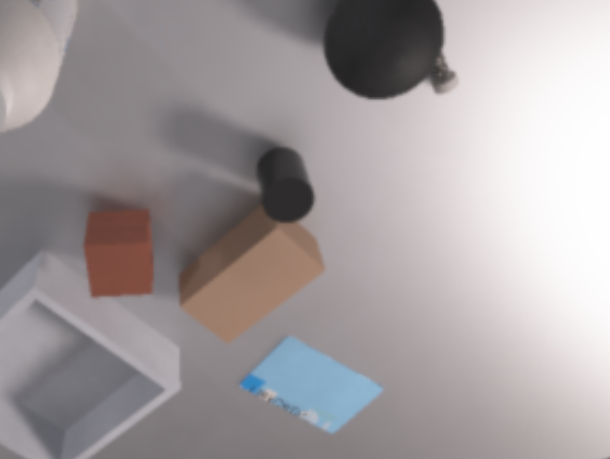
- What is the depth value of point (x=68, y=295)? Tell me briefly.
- Roughly 415 millimetres.
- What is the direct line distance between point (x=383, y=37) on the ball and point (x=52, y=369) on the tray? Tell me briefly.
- Estimated: 293 millimetres.
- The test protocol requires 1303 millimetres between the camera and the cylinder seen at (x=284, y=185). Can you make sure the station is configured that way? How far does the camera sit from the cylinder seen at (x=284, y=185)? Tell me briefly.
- Looks like 390 millimetres.
